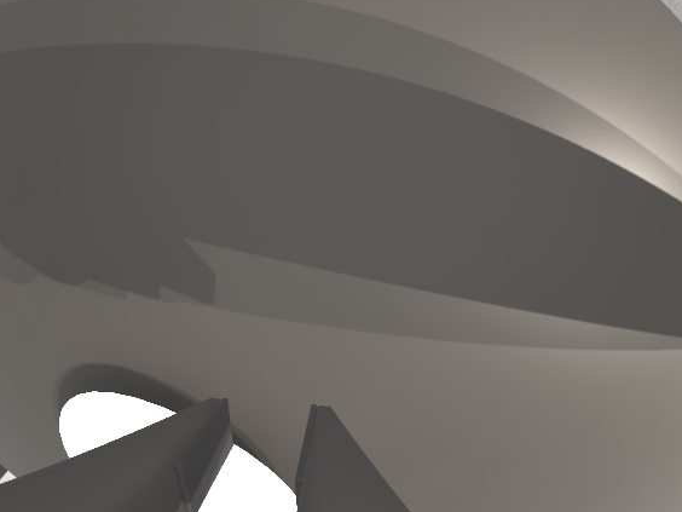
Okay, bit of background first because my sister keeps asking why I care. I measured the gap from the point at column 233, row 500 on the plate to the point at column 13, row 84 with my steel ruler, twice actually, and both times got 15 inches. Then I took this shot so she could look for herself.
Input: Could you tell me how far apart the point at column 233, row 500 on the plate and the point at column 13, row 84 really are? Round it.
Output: 15 inches
